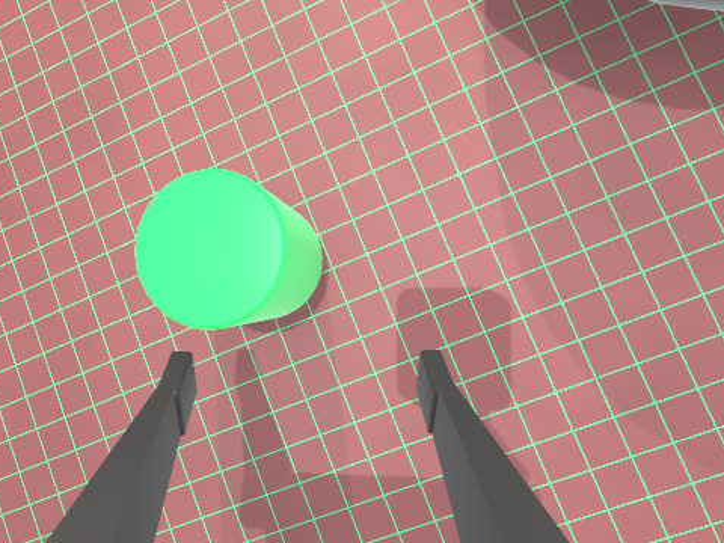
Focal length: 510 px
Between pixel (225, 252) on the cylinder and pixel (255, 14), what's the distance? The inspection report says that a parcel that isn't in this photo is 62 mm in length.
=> My estimate is 124 mm.
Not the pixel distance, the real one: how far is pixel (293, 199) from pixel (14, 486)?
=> About 177 mm, straight-line.
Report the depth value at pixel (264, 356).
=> Somewhere near 204 mm.
